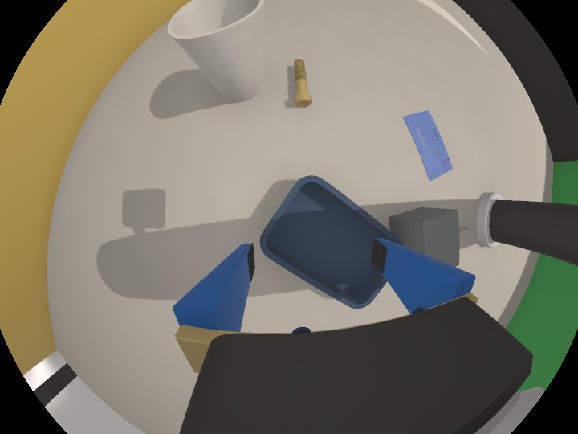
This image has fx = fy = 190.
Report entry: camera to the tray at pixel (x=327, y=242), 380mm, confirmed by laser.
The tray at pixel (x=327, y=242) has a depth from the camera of 380mm.
